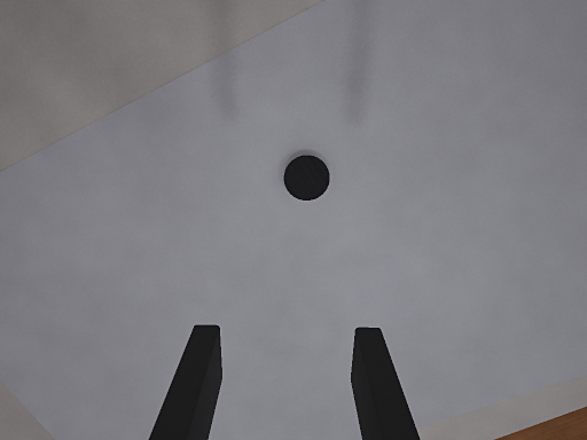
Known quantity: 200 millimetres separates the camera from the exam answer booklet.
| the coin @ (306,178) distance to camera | 158 millimetres |
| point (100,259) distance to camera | 175 millimetres |
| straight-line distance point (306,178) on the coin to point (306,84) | 37 millimetres |
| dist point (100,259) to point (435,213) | 154 millimetres |
